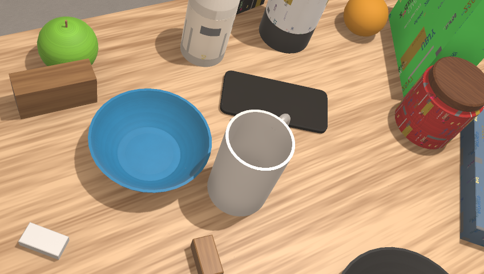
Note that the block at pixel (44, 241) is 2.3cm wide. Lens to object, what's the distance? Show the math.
Physical span = 2.3 cm (given)
Endpoints: (39, 252), (48, 229)
Span in pixels = √((48 − 39)² + (252 − 229)²) = 25 px
Focal length ≈ 510 px
Depth = focal length × physical span / span in pixels = 510 × 2.3 / 25 = 46.9 cm
